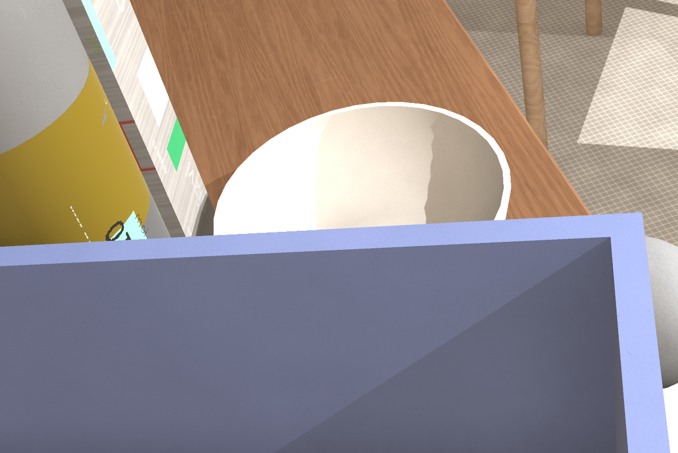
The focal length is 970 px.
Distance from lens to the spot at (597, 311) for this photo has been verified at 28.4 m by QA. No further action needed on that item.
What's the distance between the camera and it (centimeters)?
I think there's been a mix-up: it looks like 28.4 cm, not 28.4 m.
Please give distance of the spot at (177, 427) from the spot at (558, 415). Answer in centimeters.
Looks like 13.9 cm.
